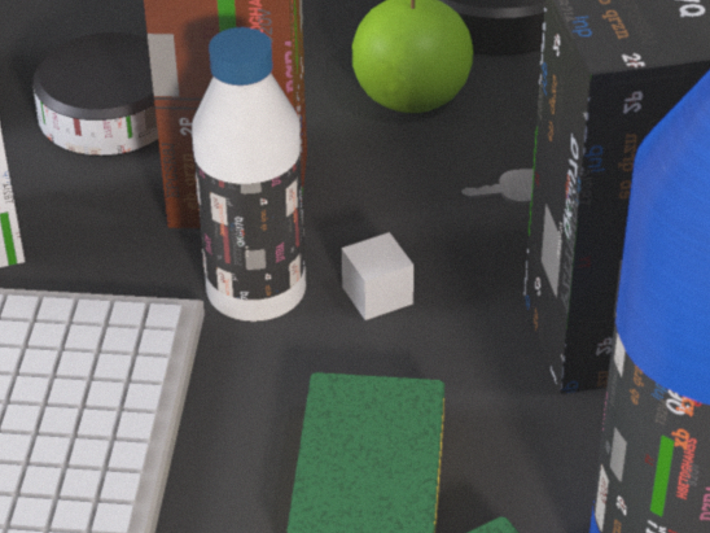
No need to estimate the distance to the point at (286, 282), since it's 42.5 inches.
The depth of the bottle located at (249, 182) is 39.9 inches.
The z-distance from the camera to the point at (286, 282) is 42.5 inches.
